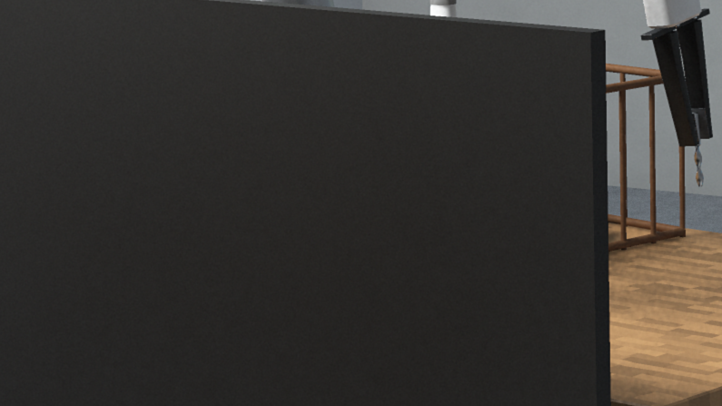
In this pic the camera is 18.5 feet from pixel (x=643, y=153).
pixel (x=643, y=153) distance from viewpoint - 18.5 feet
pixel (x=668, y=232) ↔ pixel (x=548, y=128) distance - 2.3 feet
